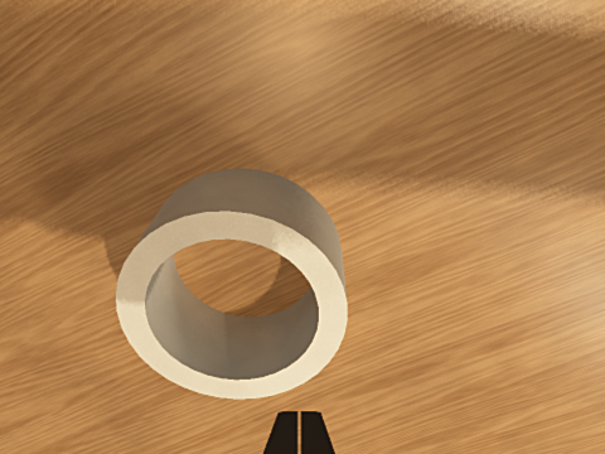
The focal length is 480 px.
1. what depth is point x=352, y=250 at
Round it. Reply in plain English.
The camera is 25 cm from point x=352, y=250.
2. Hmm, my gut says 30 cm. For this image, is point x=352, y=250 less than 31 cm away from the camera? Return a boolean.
true
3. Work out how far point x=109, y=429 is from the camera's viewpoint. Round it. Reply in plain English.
32 cm from the camera.
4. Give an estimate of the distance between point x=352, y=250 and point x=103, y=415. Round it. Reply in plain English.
Looks like 20 cm.
